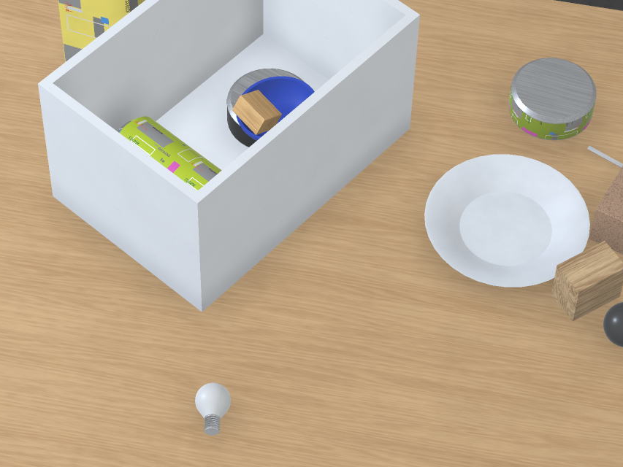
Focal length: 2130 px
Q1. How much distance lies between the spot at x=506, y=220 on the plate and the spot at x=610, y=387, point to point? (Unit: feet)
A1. Roughly 0.7ft in a straight line.

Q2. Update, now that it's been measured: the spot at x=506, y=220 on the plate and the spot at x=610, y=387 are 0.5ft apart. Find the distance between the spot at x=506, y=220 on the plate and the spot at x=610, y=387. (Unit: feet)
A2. 0.5ft, as you mentioned.

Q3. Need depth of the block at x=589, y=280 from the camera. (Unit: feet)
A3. The camera is 4.8ft from the block at x=589, y=280.

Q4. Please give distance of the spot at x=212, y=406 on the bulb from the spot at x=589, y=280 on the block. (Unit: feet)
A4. I get 0.9ft.

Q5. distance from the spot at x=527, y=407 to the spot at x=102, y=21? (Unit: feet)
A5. 1.3ft

